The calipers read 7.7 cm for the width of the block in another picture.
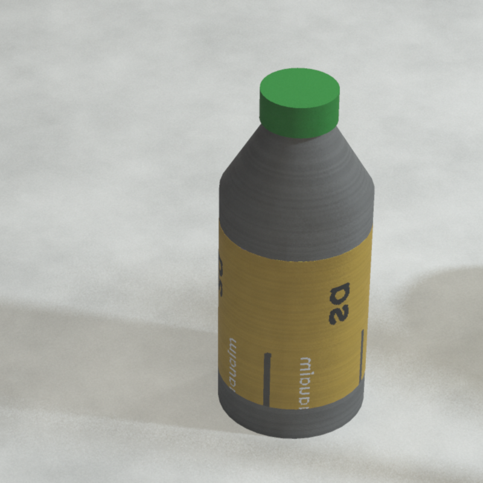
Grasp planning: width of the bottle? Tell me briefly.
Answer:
roughly 6 cm
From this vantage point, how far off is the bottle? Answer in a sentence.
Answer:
The depth is 81 cm.
